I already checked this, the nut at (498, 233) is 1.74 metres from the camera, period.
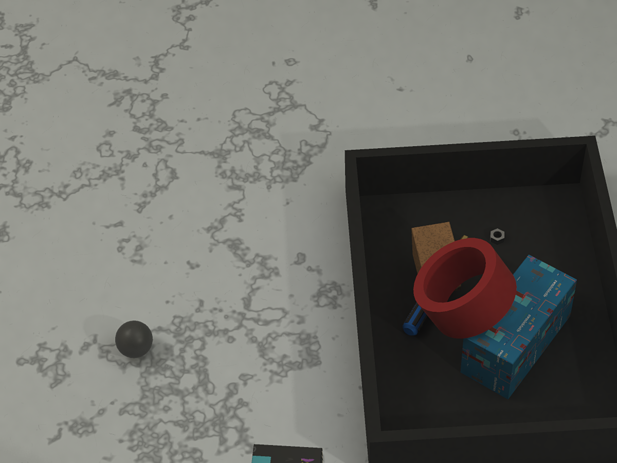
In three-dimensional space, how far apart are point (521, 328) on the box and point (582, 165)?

0.28 metres.

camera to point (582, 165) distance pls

1.76 metres.

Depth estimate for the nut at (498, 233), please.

1.74 metres.

